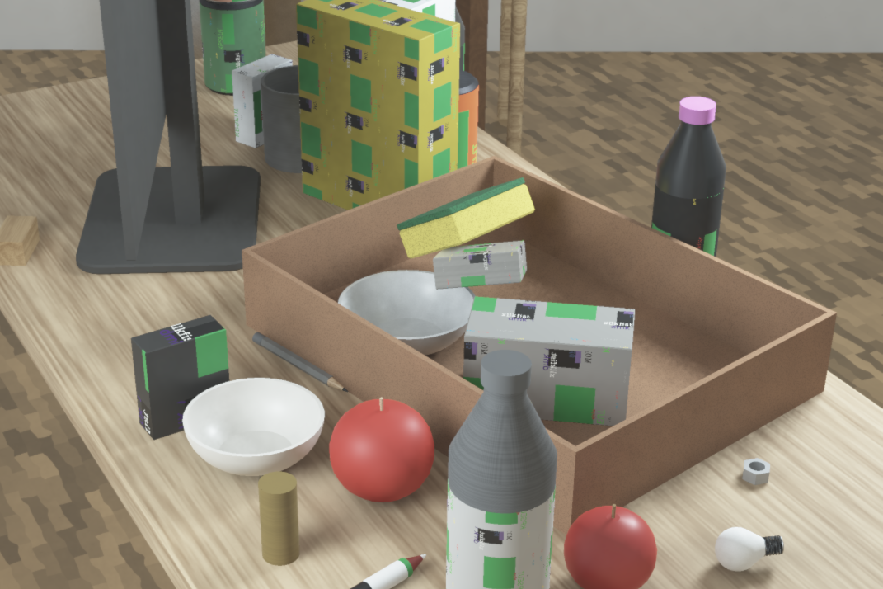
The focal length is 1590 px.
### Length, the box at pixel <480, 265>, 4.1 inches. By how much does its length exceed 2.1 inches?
2 inches

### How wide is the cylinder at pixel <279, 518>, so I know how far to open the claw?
1.4 inches

